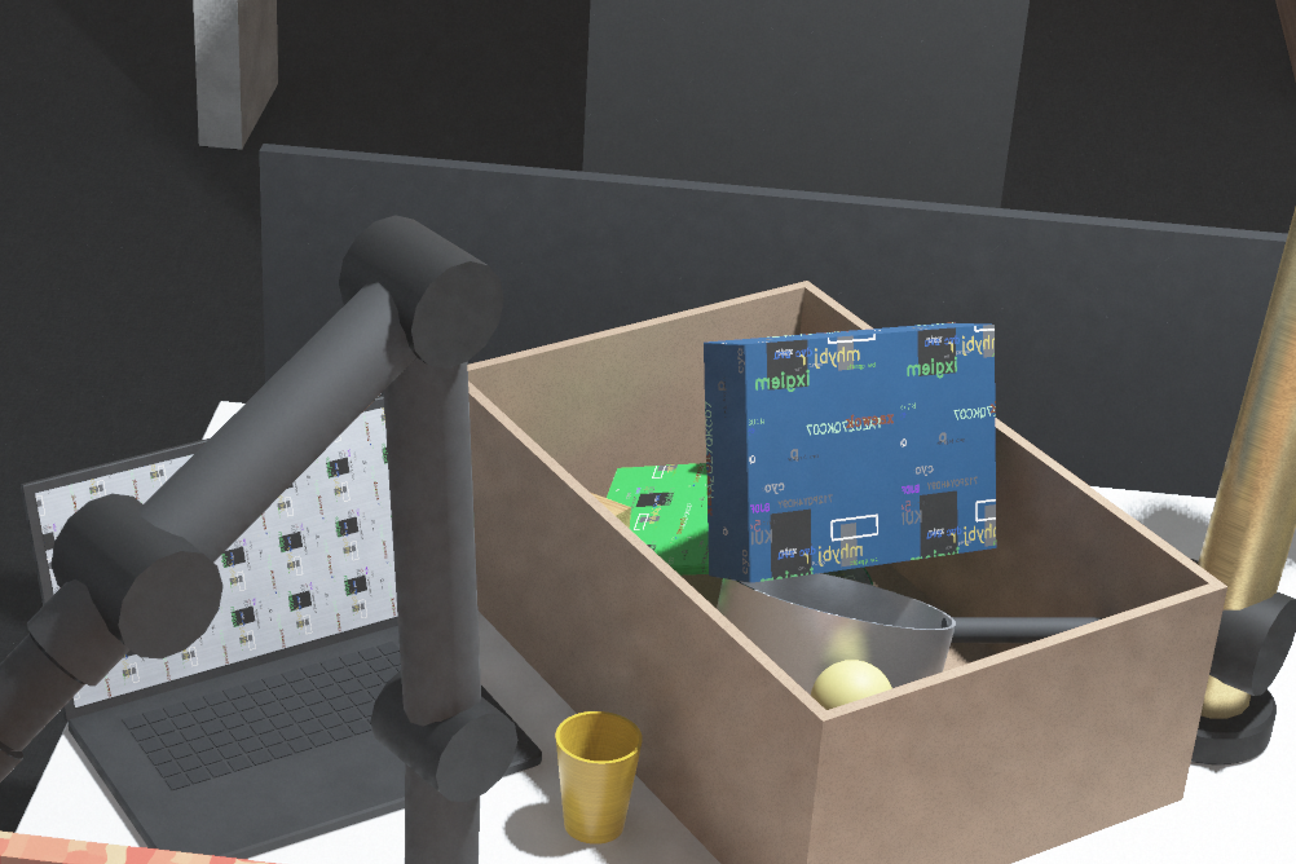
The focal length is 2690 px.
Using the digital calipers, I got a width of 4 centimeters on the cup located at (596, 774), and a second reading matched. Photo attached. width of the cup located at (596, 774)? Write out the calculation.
True size = 4.0 cm (your figure)
No estimate is needed, so the answer is 4.0 cm.
